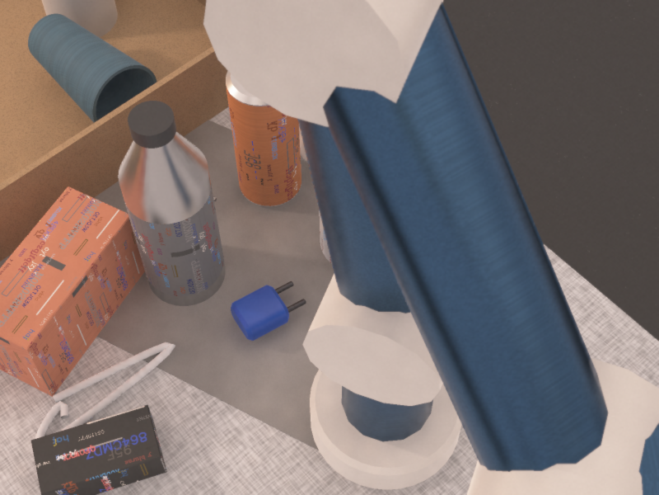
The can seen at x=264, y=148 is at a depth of 79 centimetres.
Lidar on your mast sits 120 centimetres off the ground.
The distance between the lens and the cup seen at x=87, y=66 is 85 centimetres.
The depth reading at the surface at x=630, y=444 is 44 centimetres.
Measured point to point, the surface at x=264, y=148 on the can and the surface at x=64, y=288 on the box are 18 centimetres apart.
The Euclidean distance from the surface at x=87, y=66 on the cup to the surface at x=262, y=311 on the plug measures 26 centimetres.
